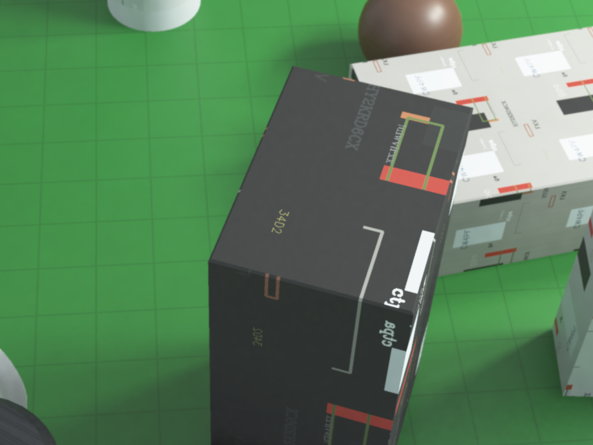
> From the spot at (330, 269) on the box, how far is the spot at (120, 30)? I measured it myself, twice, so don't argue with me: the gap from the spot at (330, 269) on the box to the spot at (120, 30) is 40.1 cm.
It's 40.1 cm.
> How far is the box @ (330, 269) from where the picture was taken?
It's 44.8 cm away.
